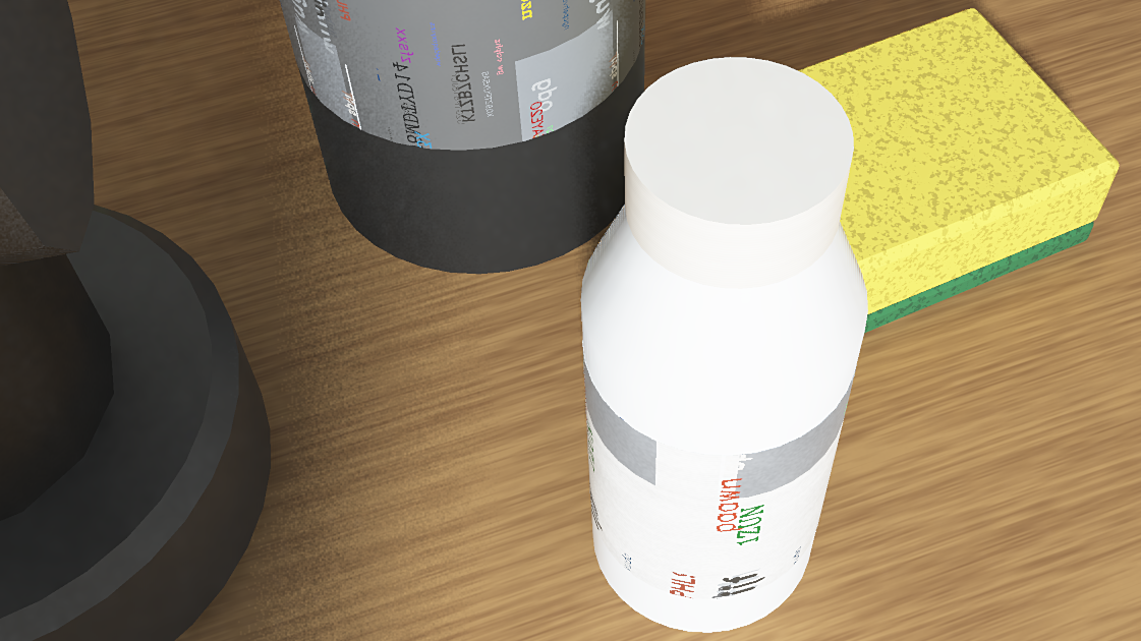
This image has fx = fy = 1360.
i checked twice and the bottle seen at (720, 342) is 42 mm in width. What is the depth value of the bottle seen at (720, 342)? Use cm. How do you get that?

True size = 4.2 cm (given)
Opposite edges: (581, 312), (854, 375)
Size in pixels = sqrt((854 - 581)^2 + (375 - 312)^2) = 280 px
Distance from the camera = focal length * true size / size in pixels = 1360 * 4.2 / 280 = 20.4 cm
